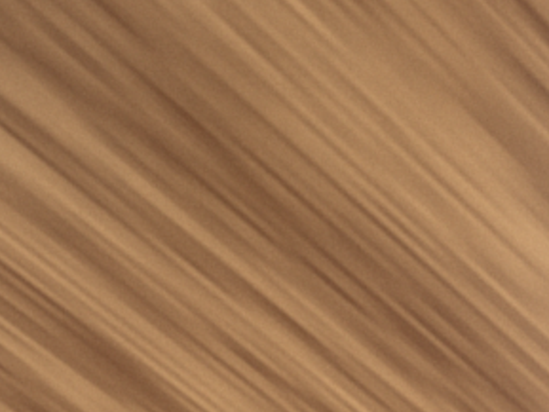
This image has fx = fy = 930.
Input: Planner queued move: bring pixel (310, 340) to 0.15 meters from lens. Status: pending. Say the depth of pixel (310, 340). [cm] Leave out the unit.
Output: 17.6
